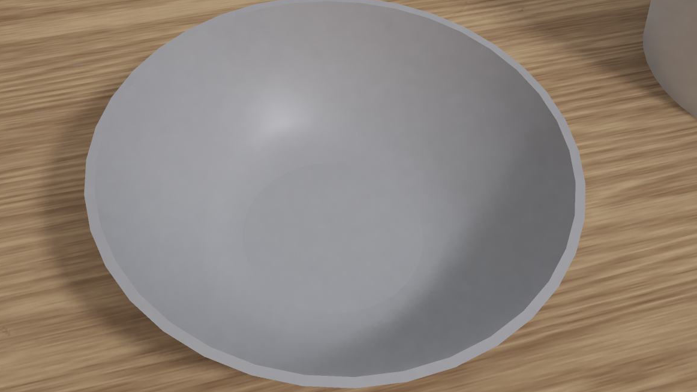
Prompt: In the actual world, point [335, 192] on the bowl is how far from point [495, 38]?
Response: Estimated: 11.6 cm.

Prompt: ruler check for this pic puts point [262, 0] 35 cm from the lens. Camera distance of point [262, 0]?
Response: According to the information above, 35 cm.

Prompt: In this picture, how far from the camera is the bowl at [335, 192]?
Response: The camera is 28.2 cm from the bowl at [335, 192].

